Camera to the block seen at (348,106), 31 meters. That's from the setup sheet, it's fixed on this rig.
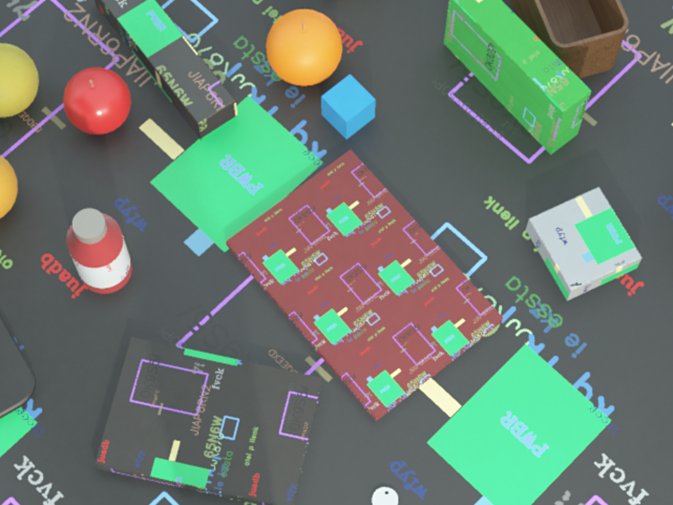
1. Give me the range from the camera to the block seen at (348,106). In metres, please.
About 1.53 meters, going by the photo. Is 31 meters a typo?
